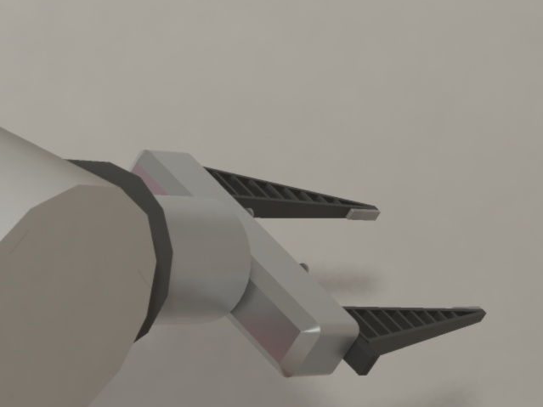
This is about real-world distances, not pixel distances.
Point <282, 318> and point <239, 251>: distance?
0.029 metres

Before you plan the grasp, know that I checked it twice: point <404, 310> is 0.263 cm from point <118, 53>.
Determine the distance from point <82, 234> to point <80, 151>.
0.415 metres

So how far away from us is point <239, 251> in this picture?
0.763 metres

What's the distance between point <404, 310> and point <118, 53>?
Roughly 0.263 metres. The 0.263 cm figure must have the wrong number or unit.

